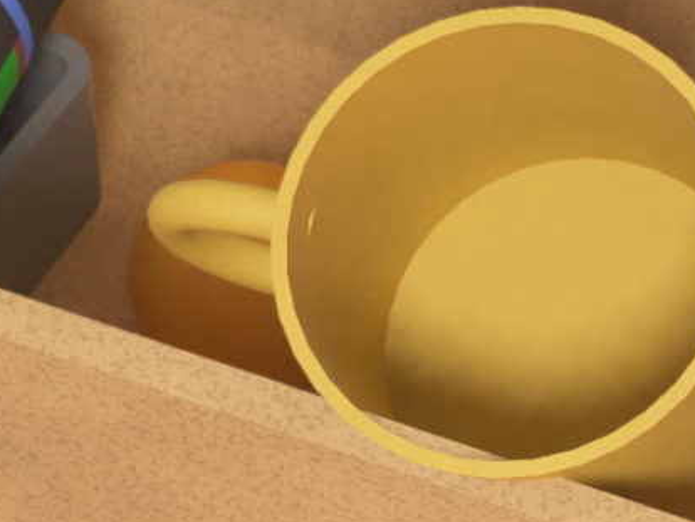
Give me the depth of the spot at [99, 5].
946 mm
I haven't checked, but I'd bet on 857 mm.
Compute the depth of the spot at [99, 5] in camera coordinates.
946 mm
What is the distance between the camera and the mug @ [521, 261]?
706 mm
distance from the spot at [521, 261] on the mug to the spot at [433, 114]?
58 mm
